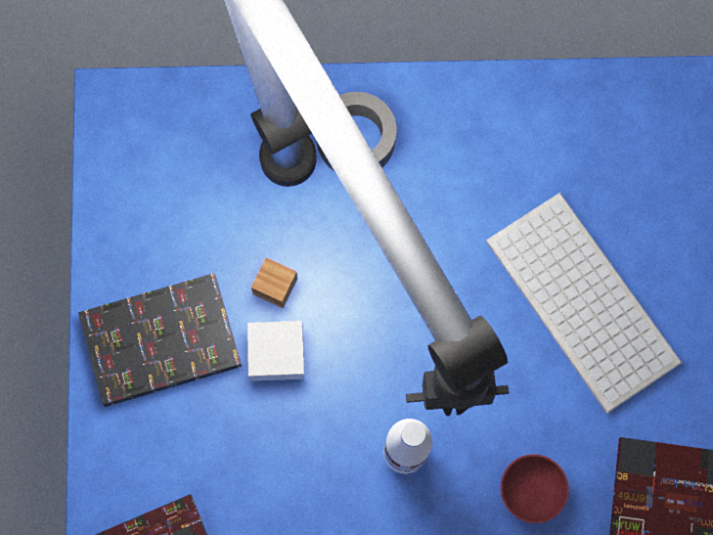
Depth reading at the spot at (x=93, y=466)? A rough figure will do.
1.9 m

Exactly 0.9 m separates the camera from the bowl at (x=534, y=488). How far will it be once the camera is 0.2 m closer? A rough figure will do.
0.7 m

